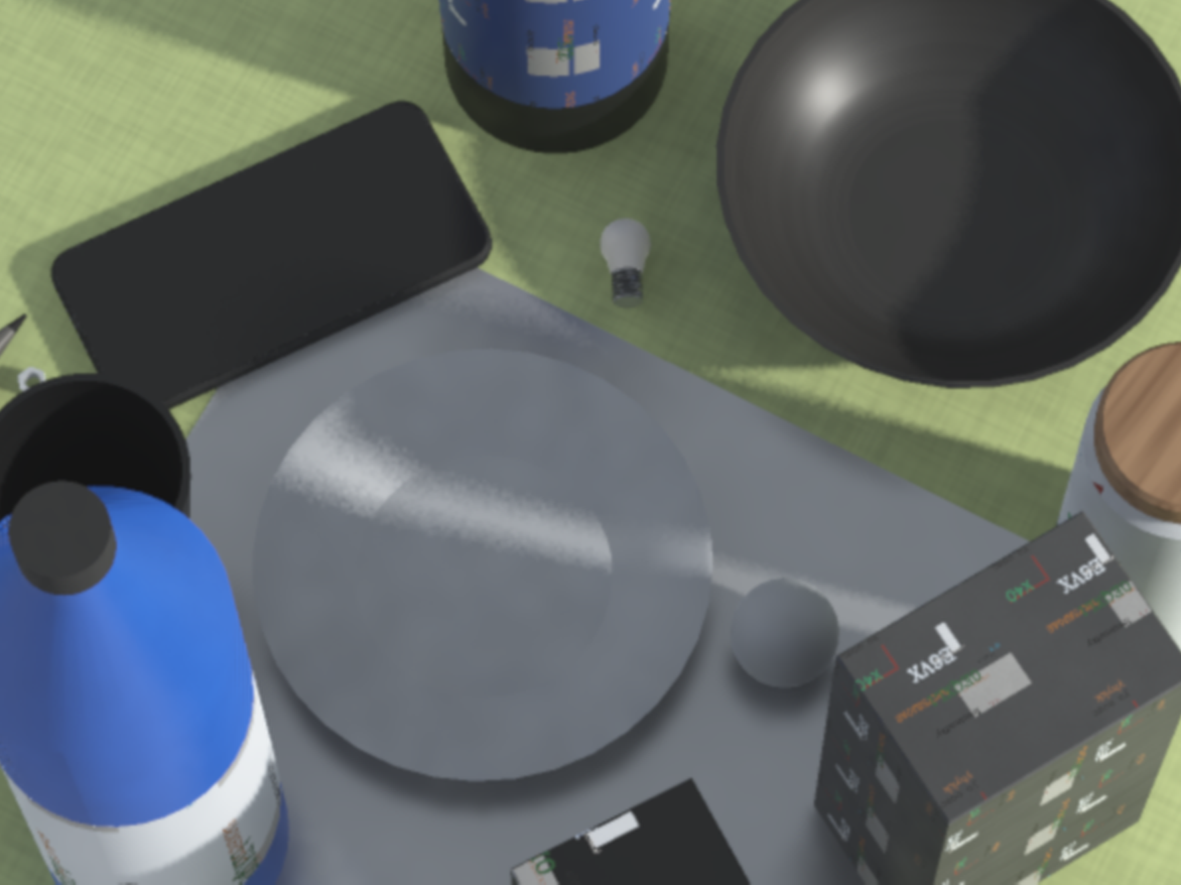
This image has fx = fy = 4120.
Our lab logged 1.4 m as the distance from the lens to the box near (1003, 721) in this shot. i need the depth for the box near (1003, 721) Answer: 1.4 m.
